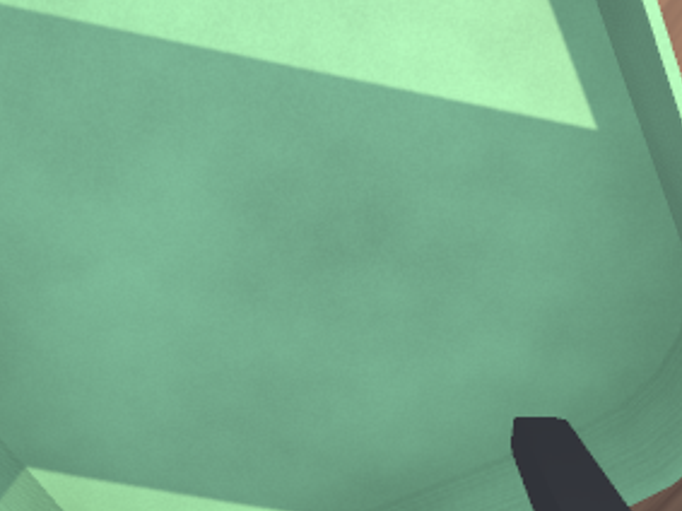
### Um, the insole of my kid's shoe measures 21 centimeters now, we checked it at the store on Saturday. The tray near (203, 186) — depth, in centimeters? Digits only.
17.7

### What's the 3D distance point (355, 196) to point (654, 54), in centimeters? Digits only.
6.4

